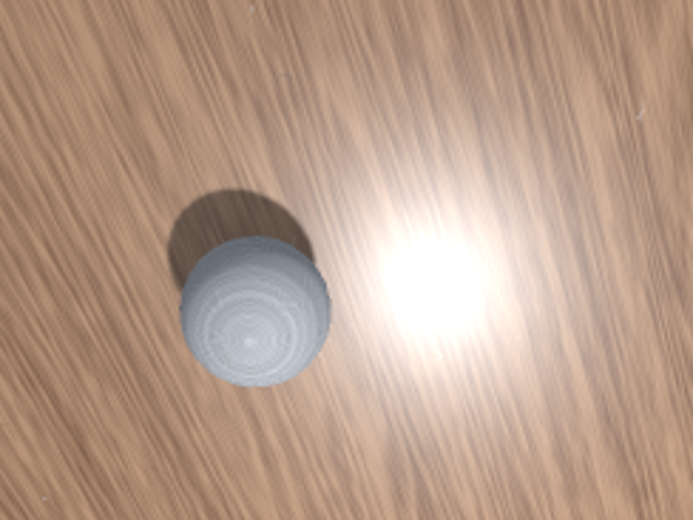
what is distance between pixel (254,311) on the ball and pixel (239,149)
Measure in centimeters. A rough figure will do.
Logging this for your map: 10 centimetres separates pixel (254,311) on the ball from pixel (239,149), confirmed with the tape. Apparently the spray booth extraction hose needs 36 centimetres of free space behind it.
10 centimetres

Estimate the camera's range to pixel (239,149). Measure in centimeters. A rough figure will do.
38 centimetres

